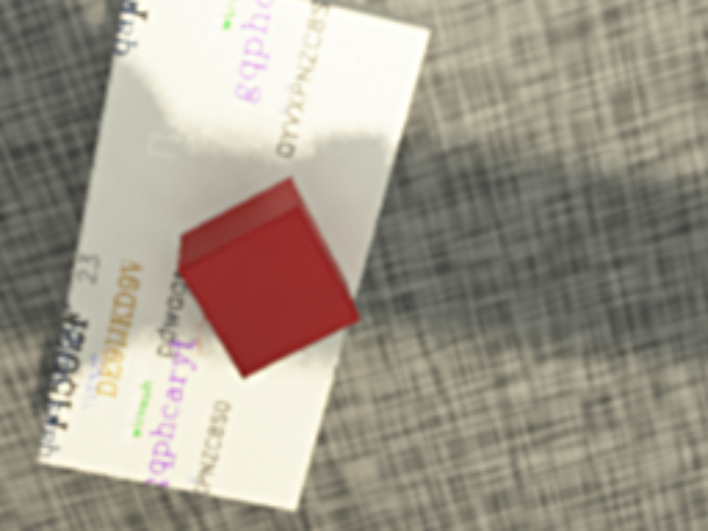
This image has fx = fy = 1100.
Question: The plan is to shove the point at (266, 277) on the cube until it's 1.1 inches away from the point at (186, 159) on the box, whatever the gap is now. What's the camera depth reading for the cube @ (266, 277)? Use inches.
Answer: 9 inches

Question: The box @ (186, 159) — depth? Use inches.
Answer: 9.8 inches

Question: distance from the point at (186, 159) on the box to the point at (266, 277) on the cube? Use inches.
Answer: 1.5 inches

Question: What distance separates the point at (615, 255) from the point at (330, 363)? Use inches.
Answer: 3.5 inches

